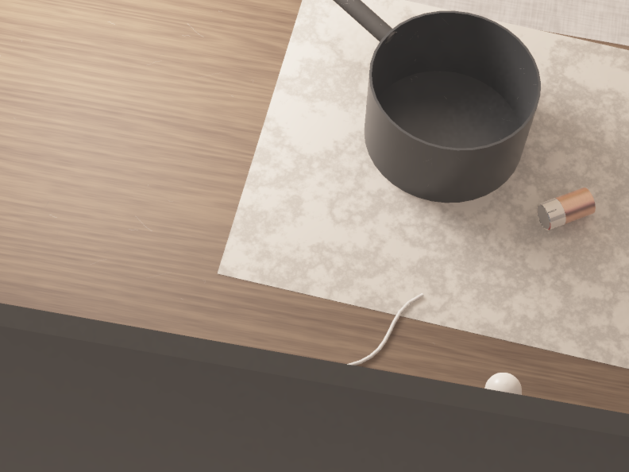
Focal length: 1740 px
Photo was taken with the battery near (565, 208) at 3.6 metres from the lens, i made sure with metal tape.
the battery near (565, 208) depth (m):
3.6
